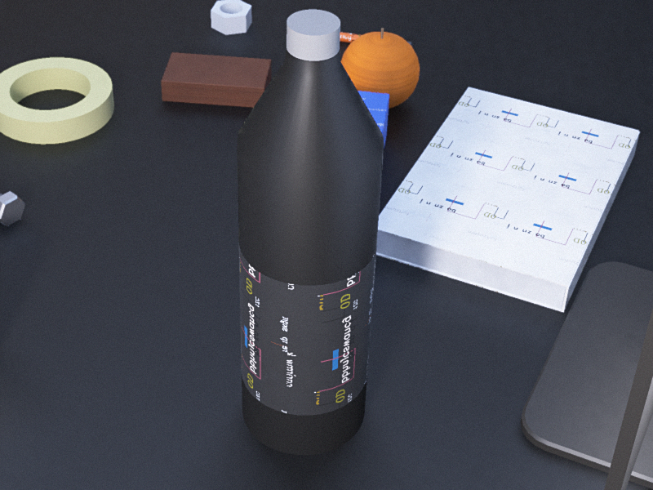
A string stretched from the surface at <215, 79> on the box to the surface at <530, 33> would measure 36 cm.
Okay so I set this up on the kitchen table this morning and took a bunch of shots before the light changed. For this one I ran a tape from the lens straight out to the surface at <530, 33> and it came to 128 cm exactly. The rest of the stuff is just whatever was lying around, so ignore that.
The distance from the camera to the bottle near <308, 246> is 70 cm.
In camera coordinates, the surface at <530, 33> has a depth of 128 cm.
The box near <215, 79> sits 115 cm from the camera.
